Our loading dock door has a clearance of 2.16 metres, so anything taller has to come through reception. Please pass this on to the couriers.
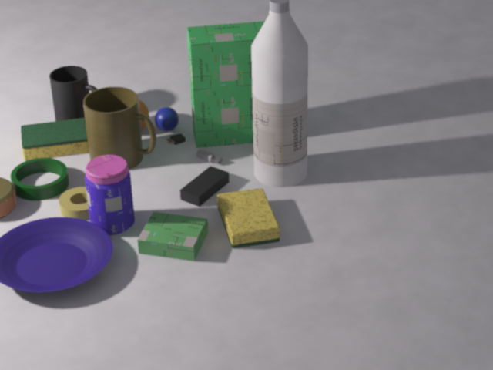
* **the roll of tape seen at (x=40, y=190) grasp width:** 0.09 metres
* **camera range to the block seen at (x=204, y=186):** 1.78 metres
